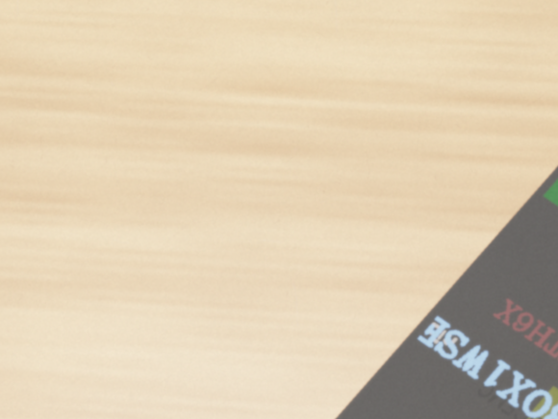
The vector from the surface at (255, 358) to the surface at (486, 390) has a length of 4 cm.
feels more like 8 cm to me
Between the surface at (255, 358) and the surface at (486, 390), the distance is 4 cm.
